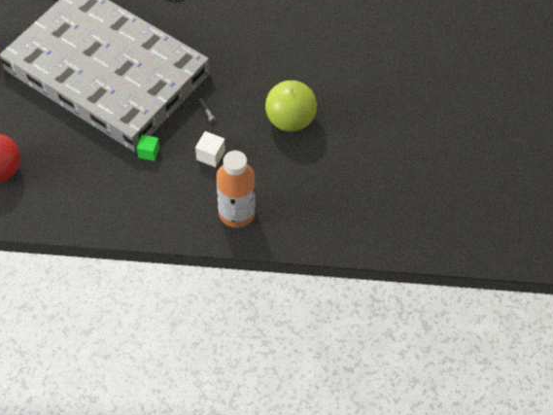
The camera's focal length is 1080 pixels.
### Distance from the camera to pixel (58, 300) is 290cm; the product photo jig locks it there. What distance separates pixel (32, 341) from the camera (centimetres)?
284 centimetres

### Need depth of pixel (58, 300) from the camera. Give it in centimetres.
290 centimetres

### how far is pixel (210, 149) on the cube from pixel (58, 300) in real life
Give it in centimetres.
114 centimetres

